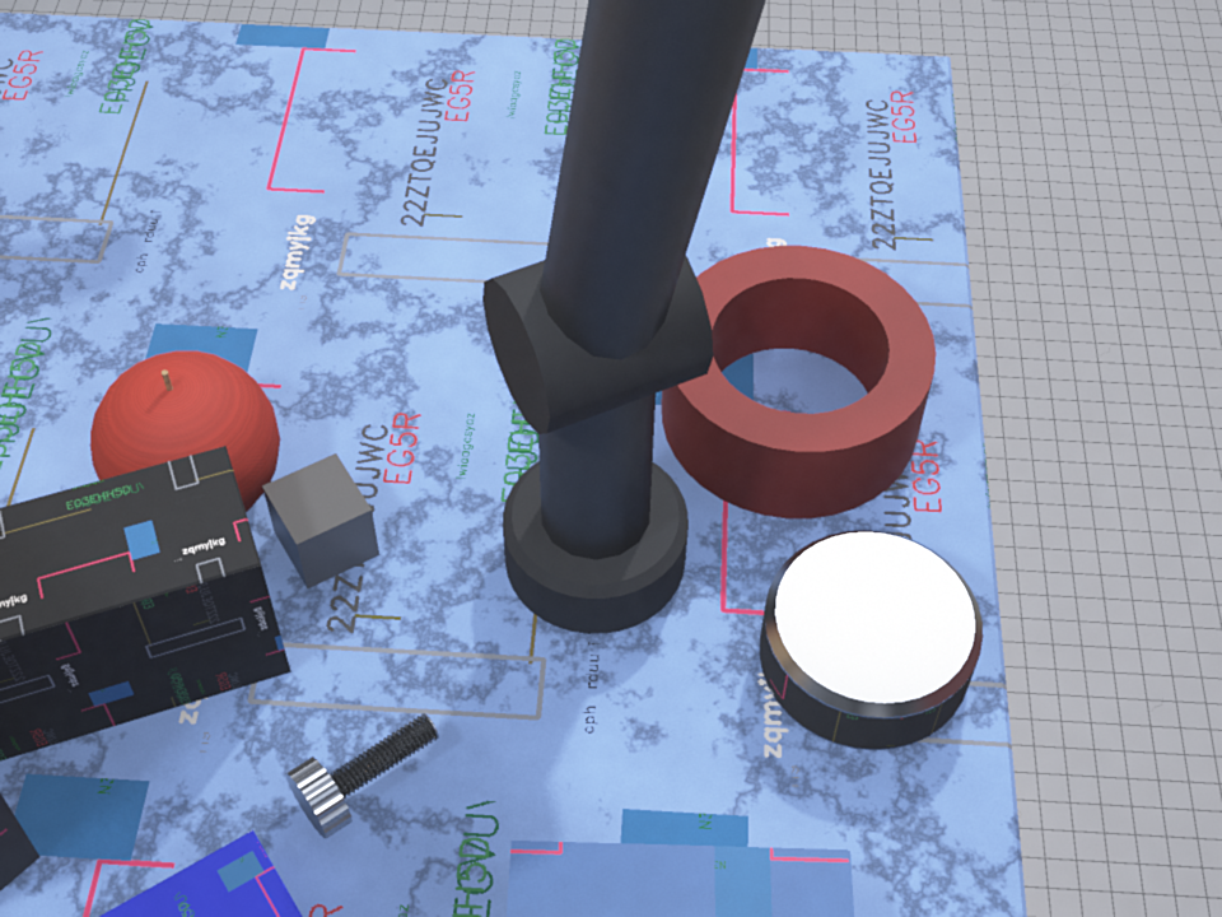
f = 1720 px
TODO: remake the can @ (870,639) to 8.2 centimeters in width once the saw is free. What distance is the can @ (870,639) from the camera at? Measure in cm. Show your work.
Real size ≈ 8.3 cm
Opposite edges: (764, 614), (975, 666)
Size in the image = √((975 − 764)² + (666 − 614)²) = 217 px
Depth = focal length × real size ÷ size in the image = 1720 × 8.3 ÷ 217 = 65.8 cm
